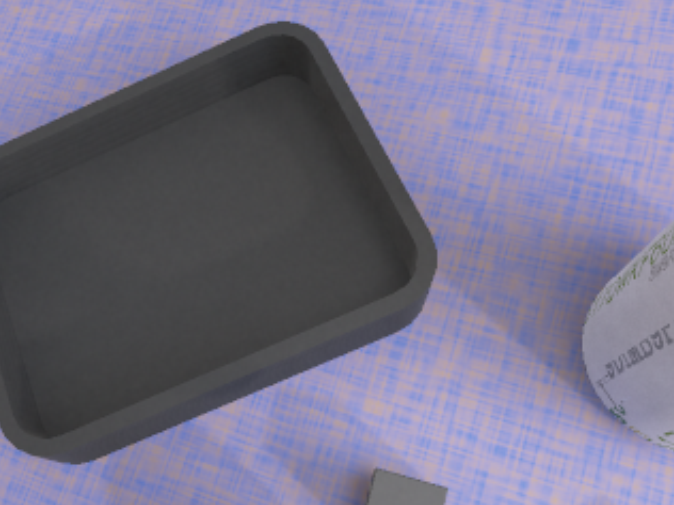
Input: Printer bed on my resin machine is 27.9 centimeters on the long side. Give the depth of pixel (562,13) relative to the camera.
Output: 29.3 centimeters
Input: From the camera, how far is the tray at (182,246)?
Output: 25.3 centimeters
